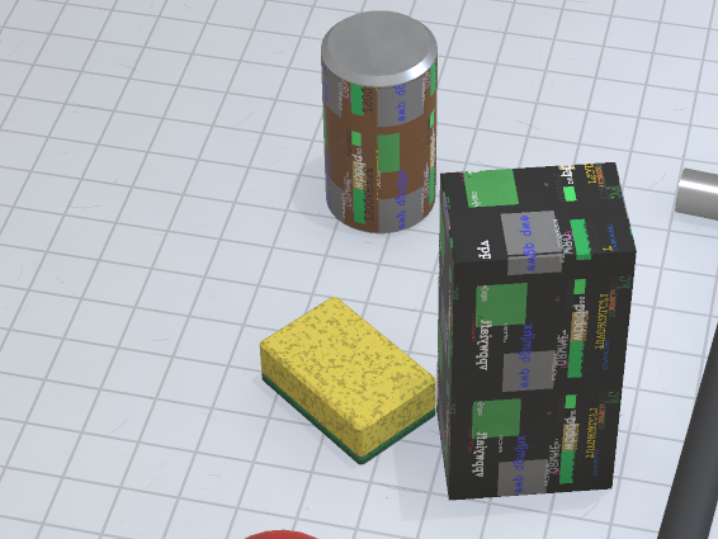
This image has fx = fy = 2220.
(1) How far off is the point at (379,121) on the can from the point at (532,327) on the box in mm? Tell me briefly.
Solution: I get 213mm.
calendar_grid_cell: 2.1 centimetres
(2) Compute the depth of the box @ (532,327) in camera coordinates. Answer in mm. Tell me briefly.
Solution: About 1082mm.
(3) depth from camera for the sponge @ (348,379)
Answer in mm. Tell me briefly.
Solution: It's roughly 1192mm from the lens.
